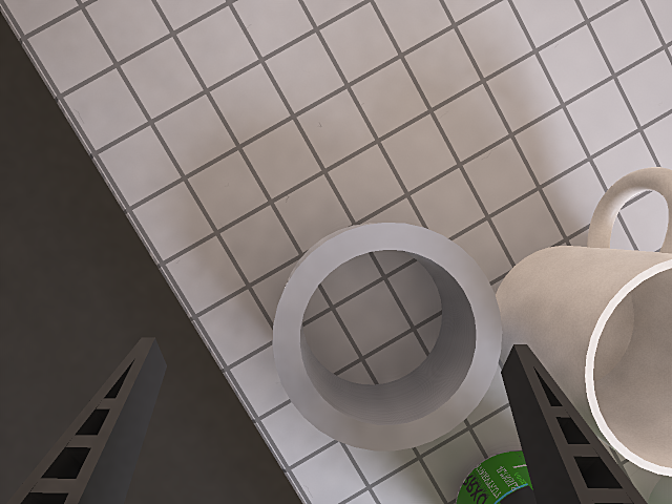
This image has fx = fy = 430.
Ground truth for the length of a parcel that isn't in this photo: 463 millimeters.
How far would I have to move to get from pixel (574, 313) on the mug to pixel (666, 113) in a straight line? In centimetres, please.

approximately 14.9 cm

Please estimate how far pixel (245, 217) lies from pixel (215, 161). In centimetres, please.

approximately 3.3 cm

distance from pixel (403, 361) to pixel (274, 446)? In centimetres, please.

approximately 8.3 cm

